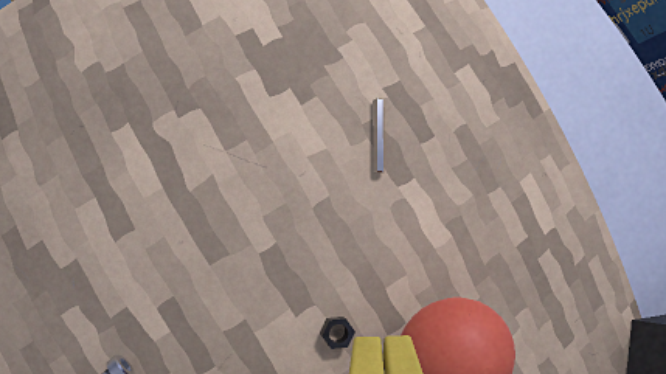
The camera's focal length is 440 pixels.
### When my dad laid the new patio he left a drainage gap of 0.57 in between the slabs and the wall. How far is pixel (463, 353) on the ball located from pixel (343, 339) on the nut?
2.2 in

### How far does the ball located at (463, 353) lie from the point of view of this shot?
5.8 in

